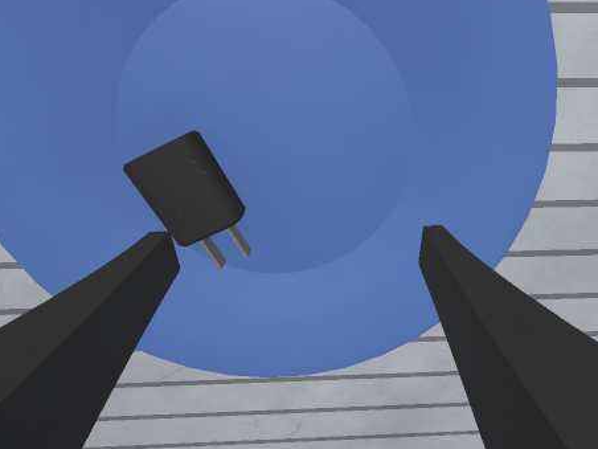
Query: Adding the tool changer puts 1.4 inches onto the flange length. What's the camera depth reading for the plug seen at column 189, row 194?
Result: The depth of the plug seen at column 189, row 194 is 4.8 inches.
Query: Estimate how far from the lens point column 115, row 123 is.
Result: Measured from the camera, point column 115, row 123 is 5.1 inches away.
